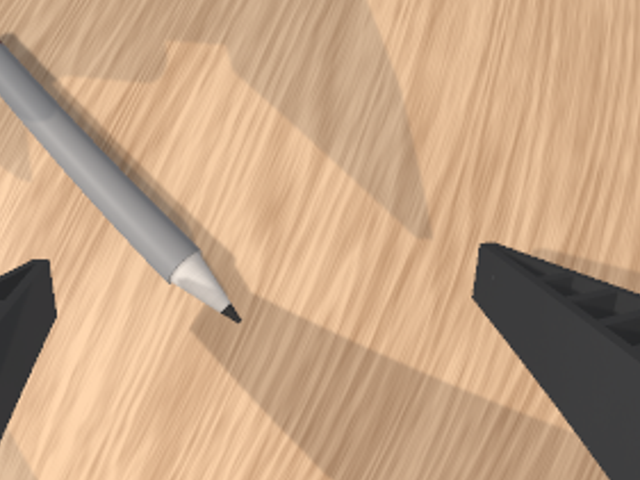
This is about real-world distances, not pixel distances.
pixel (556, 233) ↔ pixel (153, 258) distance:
101 millimeters
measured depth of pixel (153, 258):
125 millimeters
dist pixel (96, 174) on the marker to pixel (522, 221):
108 millimeters
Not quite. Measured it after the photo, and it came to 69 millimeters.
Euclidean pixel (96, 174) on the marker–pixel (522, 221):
69 millimeters
